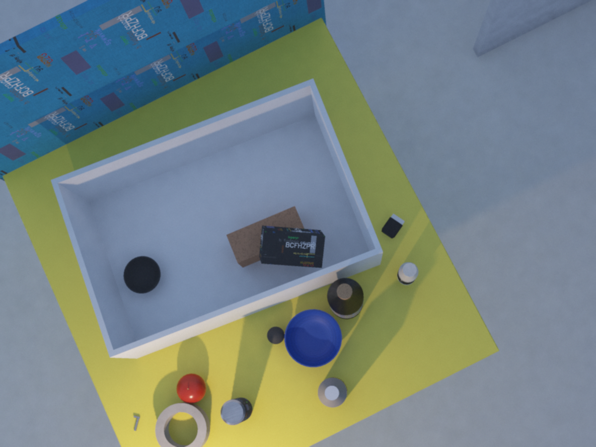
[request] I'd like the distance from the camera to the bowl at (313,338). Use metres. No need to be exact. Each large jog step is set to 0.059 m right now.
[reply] about 2 m
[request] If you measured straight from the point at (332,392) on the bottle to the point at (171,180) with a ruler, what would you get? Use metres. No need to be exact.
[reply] about 0.6 m
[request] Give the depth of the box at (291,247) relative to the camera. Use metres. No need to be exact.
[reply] about 1.8 m
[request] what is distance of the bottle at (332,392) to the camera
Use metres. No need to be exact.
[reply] about 1.8 m
